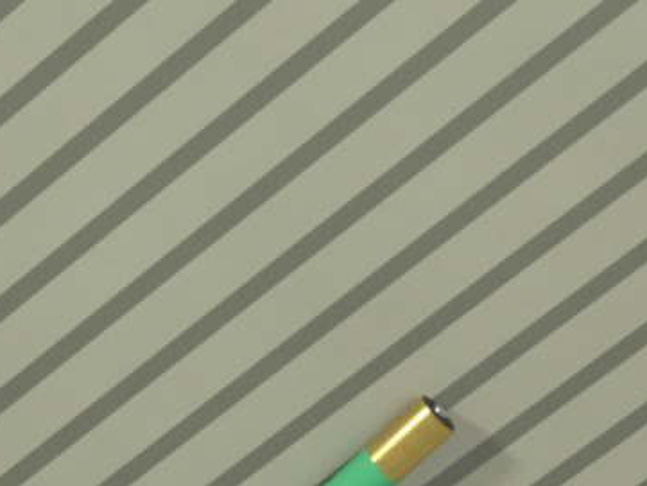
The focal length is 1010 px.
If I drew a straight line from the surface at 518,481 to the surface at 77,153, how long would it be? The distance is about 160 millimeters.
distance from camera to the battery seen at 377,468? It's 286 millimeters away.
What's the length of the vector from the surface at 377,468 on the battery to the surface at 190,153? Straight line: 103 millimeters.
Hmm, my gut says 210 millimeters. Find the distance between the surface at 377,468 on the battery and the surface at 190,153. About 103 millimeters.
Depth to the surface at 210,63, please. Around 282 millimeters.
